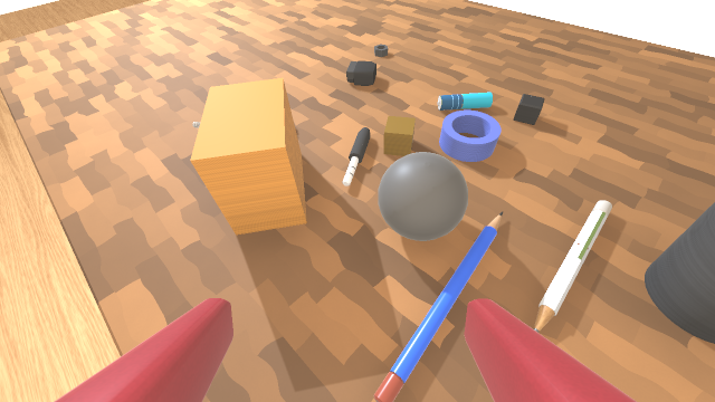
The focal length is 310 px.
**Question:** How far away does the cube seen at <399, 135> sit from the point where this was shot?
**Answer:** 25.1 centimetres.

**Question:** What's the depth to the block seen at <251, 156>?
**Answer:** 17.1 centimetres.

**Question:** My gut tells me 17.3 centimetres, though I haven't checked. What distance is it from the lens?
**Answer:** 17.1 centimetres.

